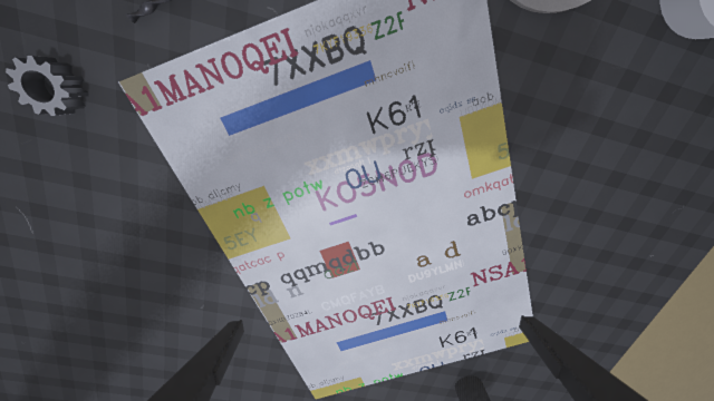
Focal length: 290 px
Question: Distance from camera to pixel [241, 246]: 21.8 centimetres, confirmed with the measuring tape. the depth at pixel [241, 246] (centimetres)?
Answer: 21.8 centimetres

